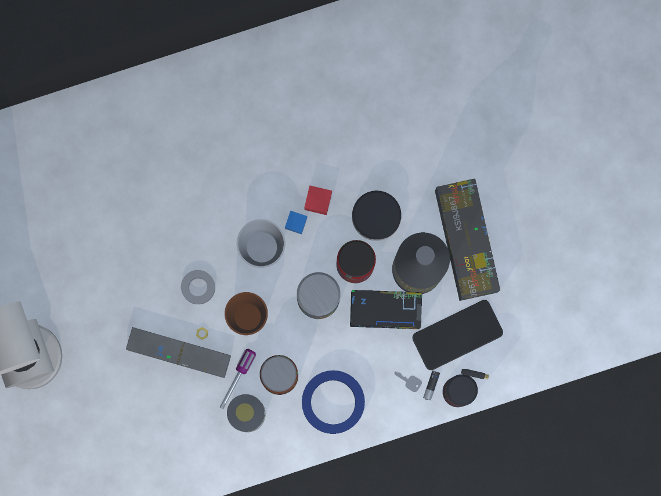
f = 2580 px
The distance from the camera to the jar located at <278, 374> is 4.32 m.
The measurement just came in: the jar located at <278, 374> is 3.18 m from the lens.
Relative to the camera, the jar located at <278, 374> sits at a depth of 3.18 m.
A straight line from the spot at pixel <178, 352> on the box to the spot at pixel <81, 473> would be 0.2 m long.
